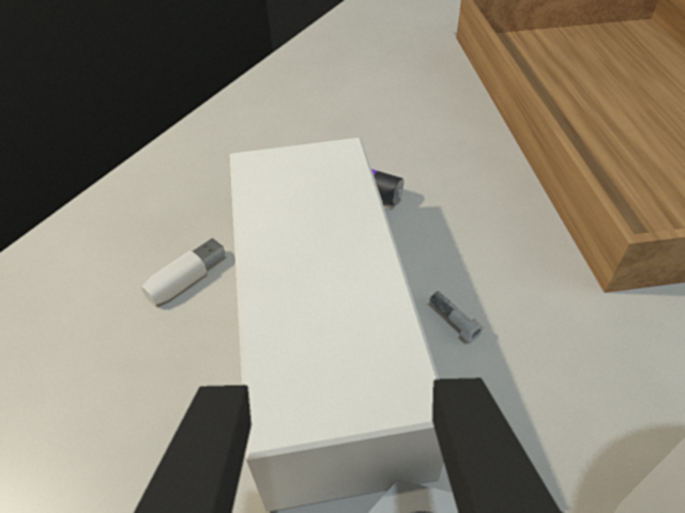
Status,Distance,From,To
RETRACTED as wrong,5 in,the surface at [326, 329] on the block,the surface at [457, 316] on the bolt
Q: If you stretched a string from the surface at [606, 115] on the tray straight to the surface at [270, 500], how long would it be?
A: 10.7 in.
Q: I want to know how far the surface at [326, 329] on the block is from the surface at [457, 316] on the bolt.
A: 2.7 in.
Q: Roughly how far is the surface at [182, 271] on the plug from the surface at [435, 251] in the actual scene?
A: 4.4 in.
